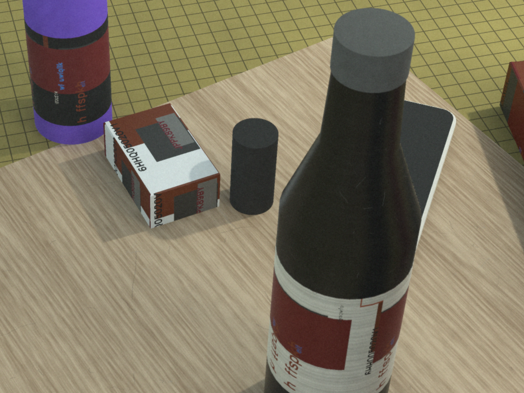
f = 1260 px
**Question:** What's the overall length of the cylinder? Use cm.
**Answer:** My estimate is 6 centimetres.

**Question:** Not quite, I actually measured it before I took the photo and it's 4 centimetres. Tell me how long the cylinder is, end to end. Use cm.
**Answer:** The stated value is 4 centimetres.

